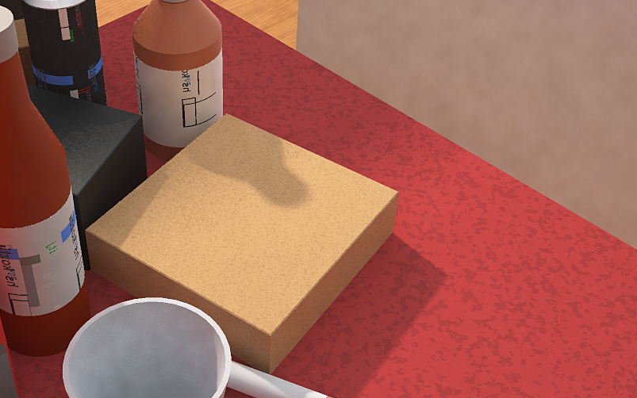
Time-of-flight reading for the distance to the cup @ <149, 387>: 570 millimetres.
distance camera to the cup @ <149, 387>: 570 millimetres.
